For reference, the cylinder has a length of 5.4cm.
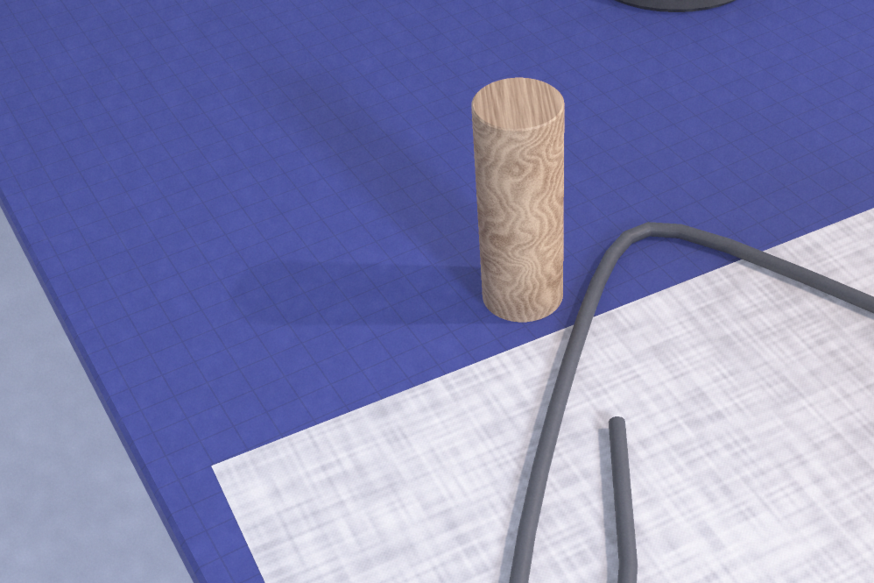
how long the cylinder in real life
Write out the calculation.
Physical size = 5.4 cm (as stated)
There's nothing to calculate: the length is 5.4 cm.
